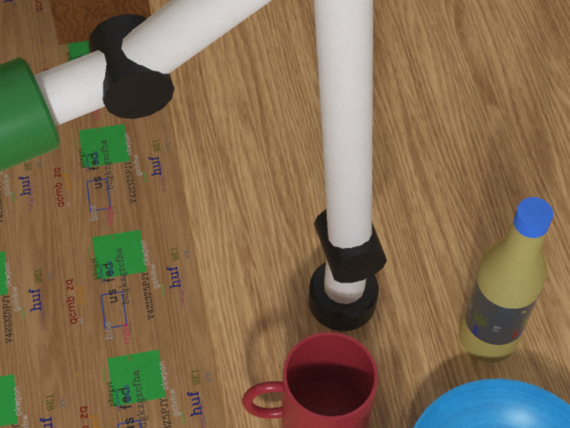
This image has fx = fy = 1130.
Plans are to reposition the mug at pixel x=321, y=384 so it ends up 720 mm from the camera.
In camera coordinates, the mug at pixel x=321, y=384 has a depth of 1100 mm.
